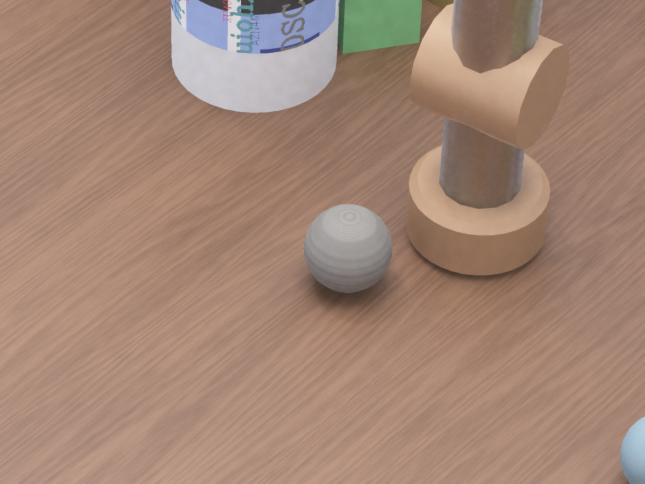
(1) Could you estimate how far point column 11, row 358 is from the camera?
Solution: 4.2 ft
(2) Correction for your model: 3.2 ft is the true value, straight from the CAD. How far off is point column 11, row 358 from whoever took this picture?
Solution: 3.2 ft
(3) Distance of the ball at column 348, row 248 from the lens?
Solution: 3.2 ft
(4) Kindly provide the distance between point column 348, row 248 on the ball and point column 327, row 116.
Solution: 0.4 ft
